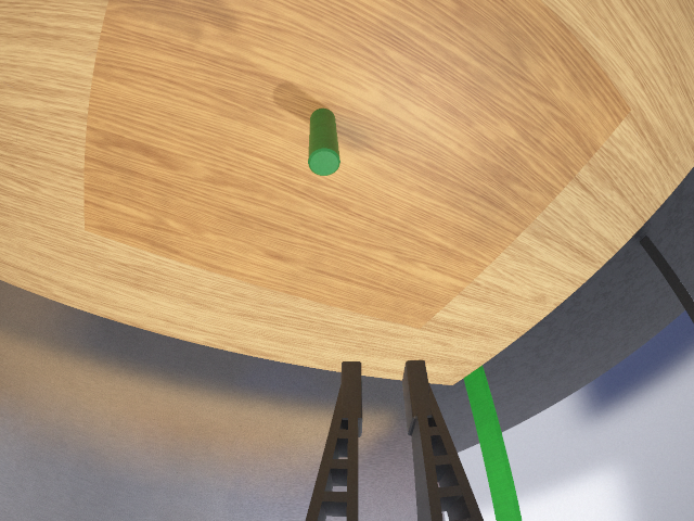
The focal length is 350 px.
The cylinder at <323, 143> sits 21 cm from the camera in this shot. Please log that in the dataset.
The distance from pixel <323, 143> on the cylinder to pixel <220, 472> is 52.2 cm.
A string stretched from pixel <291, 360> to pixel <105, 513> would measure 40 cm.
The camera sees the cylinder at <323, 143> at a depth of 21 cm.
